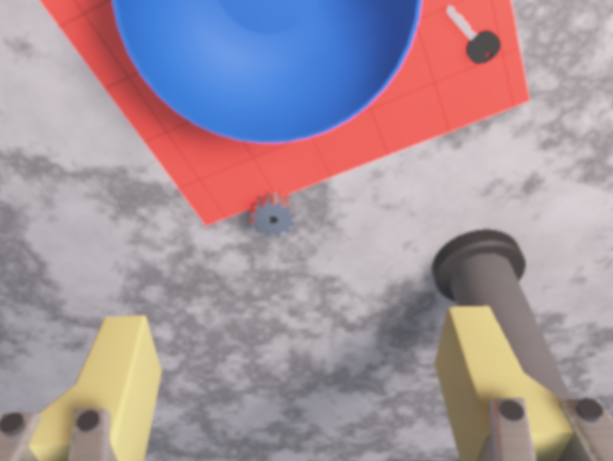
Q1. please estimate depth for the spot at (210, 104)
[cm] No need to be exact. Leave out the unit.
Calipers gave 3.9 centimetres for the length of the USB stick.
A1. 40

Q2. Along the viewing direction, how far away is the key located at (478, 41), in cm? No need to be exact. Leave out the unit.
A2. 42

